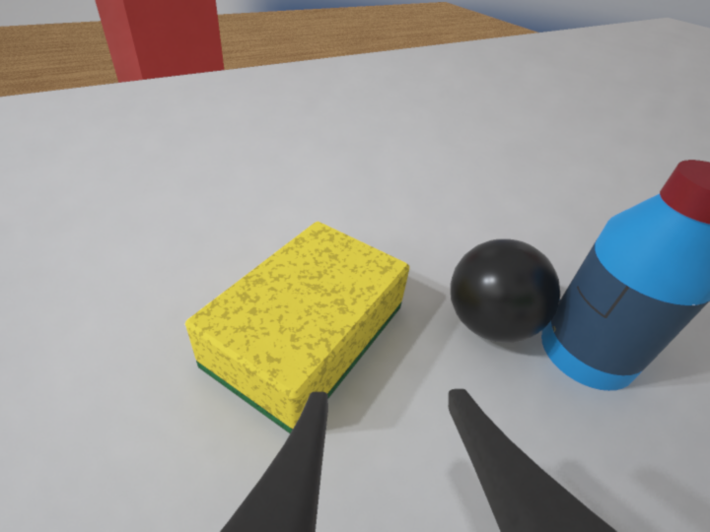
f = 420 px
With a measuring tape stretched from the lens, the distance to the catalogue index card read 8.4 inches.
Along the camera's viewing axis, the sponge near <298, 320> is 7.9 inches out.
